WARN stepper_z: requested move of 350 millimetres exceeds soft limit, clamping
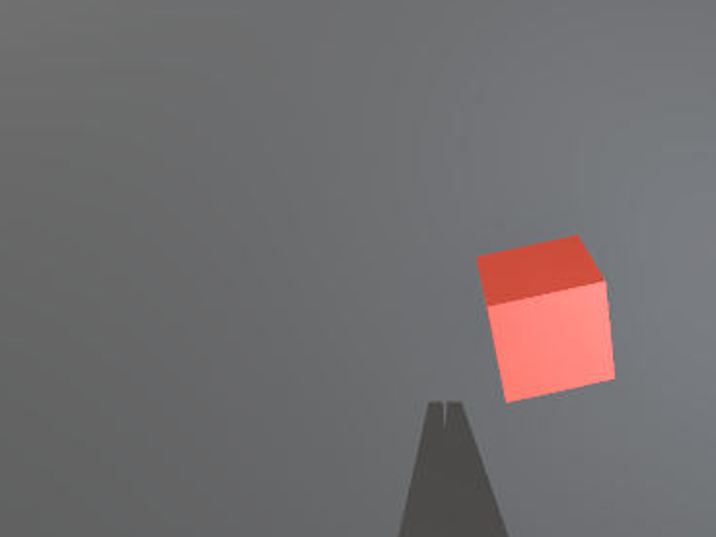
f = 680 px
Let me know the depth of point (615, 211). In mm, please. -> About 196 millimetres
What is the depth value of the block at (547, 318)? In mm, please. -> About 176 millimetres
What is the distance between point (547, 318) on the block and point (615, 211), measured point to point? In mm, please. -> About 46 millimetres
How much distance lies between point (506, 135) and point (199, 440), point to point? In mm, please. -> About 154 millimetres
